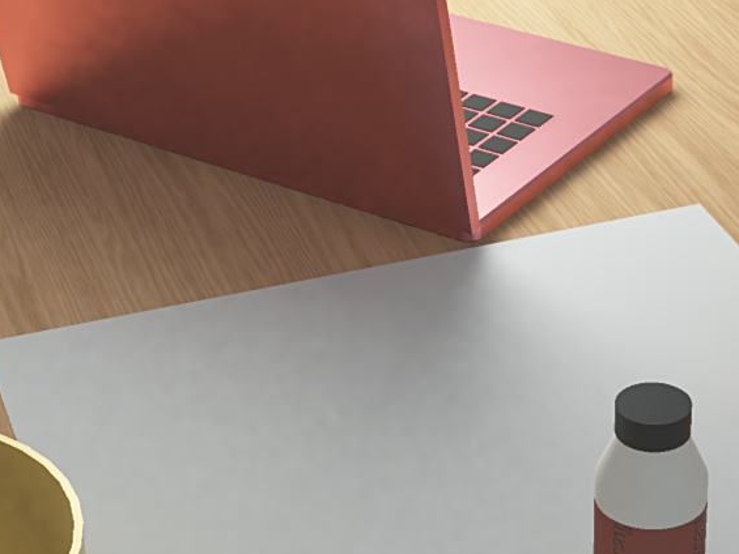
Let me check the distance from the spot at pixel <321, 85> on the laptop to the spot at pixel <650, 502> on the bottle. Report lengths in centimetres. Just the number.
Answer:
39.5
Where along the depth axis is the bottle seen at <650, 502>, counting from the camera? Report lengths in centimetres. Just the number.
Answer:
93.9
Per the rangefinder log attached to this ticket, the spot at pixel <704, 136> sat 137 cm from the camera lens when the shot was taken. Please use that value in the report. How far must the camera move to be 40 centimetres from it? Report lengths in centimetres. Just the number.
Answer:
97
